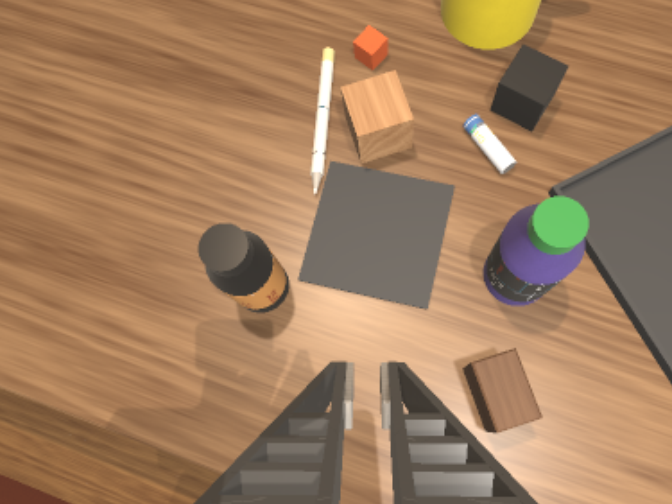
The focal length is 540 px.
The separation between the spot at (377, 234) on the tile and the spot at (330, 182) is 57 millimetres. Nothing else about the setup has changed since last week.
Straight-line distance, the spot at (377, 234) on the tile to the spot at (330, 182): 57 millimetres.
